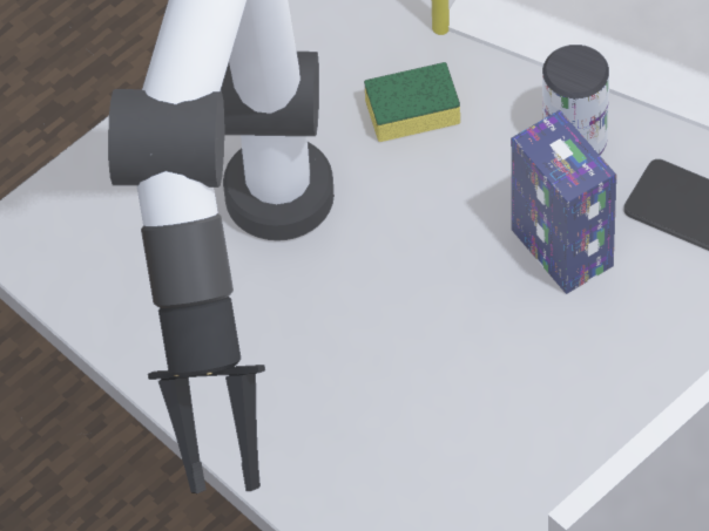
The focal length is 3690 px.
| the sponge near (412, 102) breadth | 0.09 metres |
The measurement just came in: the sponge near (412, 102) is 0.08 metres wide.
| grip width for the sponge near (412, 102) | 0.08 metres |
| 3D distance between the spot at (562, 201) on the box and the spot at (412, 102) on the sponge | 0.25 metres |
